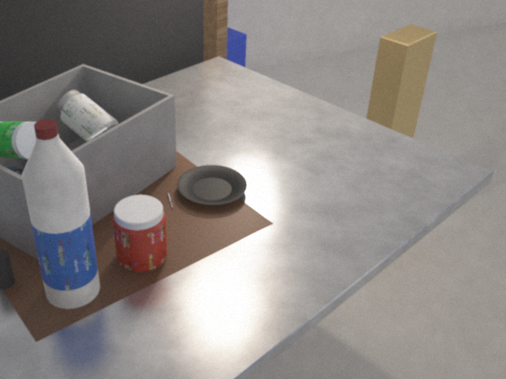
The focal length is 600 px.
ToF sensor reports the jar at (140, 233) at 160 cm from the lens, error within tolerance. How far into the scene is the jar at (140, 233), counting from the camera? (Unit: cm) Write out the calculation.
Distance from the camera = 160.0 cm (your figure)
Answer: 160.0 cm
